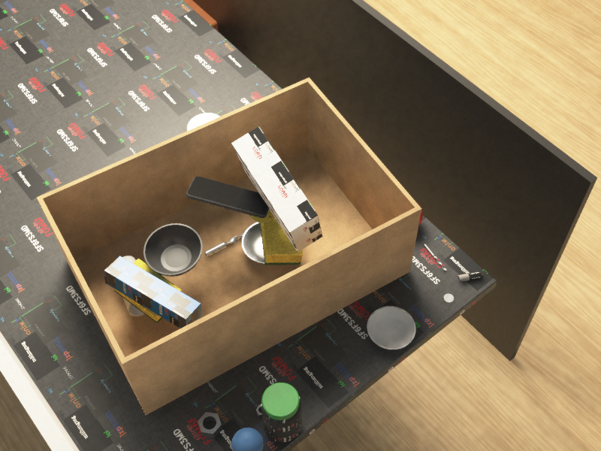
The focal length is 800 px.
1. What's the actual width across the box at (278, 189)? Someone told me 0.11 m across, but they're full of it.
Close to 0.07 m.
